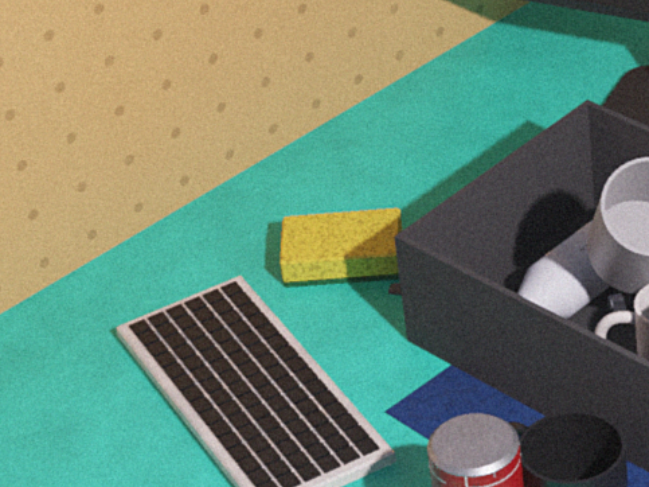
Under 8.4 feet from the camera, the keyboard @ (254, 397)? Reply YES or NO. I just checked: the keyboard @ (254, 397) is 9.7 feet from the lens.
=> NO.
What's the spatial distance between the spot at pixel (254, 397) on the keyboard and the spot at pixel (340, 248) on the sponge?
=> Approx. 0.9 feet.
